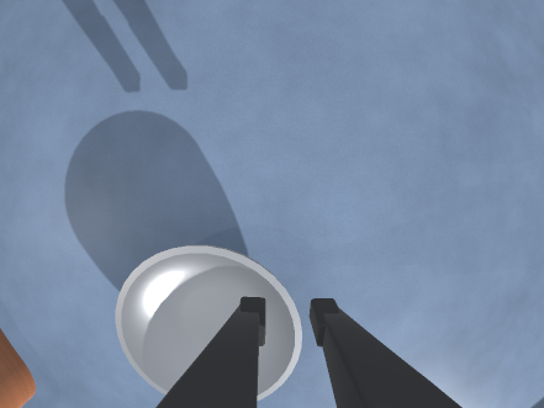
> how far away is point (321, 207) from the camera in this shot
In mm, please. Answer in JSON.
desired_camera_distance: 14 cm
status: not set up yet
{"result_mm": 142}
